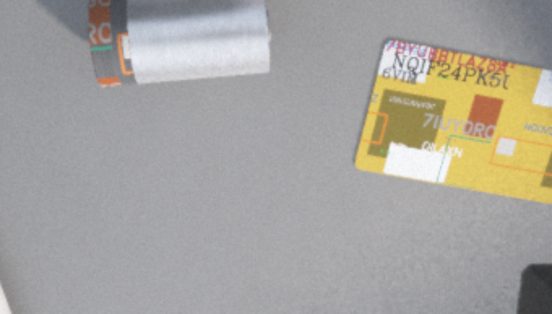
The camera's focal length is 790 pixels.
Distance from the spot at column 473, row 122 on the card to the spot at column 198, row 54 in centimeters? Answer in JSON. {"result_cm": 11.8}
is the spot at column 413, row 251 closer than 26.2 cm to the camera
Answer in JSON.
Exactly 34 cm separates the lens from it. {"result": false}
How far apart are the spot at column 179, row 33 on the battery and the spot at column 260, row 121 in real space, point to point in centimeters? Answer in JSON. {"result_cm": 6.2}
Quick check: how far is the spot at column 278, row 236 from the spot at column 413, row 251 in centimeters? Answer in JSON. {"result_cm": 5.8}
